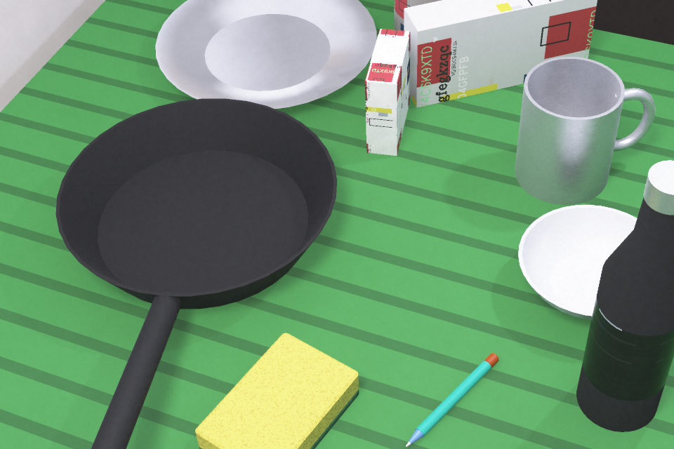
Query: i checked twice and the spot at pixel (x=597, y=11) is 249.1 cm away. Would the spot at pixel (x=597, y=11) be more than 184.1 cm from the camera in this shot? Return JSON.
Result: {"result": true}
